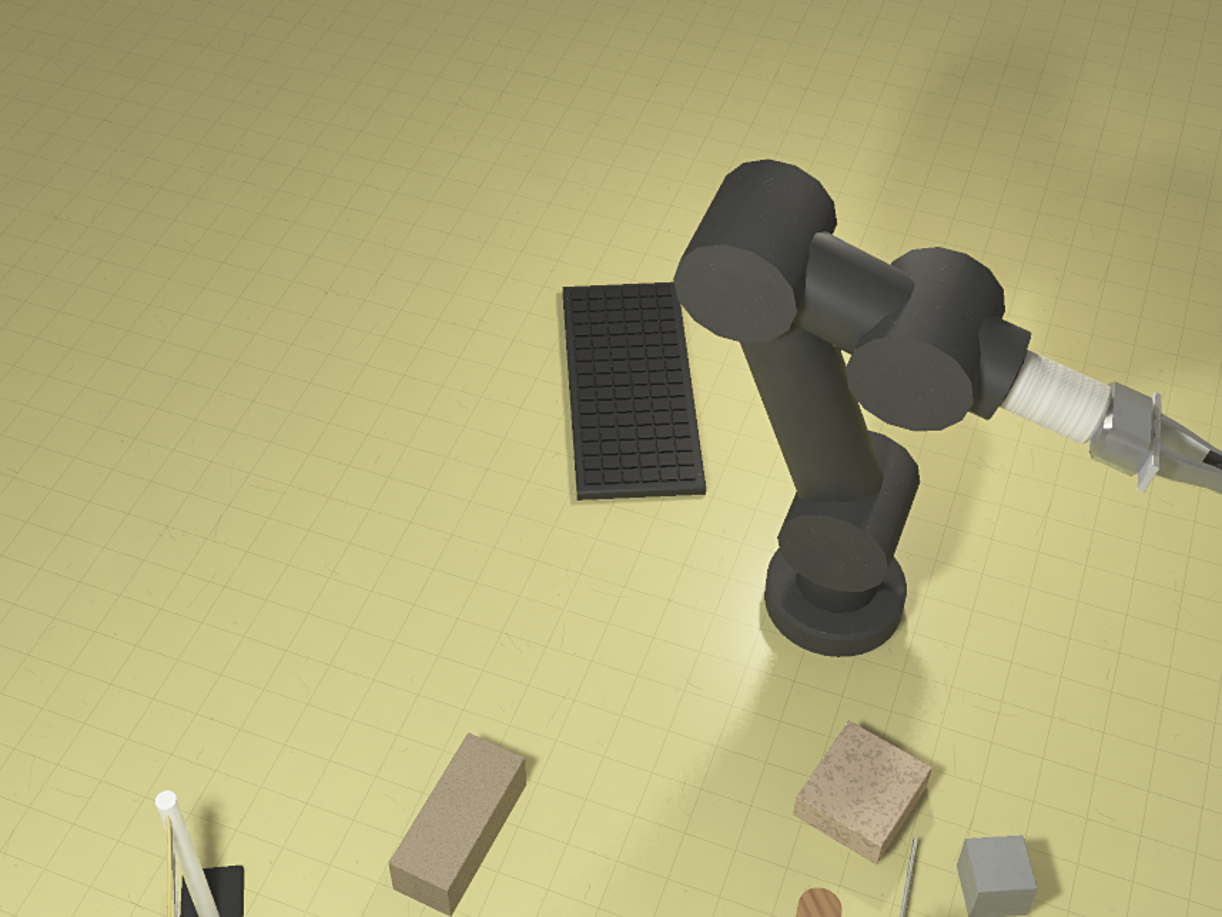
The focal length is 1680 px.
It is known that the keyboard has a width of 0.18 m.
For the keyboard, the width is 0.18 m.
